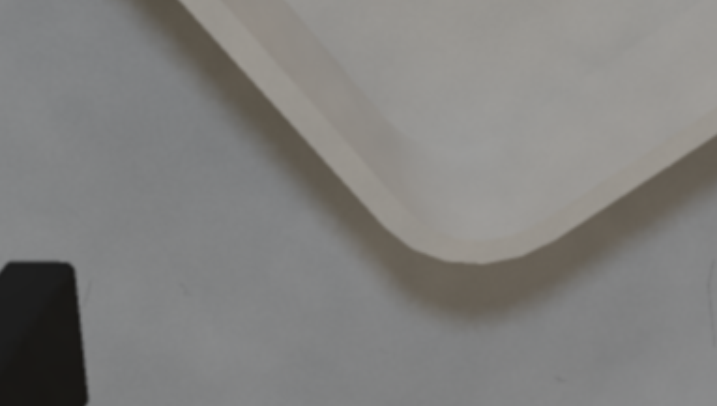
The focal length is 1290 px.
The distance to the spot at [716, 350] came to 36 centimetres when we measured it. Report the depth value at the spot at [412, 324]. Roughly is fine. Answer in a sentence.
That's 35 centimetres.
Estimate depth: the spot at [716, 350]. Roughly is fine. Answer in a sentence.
You said it's 36 centimetres.
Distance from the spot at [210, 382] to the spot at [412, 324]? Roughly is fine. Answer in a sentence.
It comes to 5 centimetres.
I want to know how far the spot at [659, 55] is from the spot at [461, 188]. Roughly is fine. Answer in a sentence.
I get 6 centimetres.
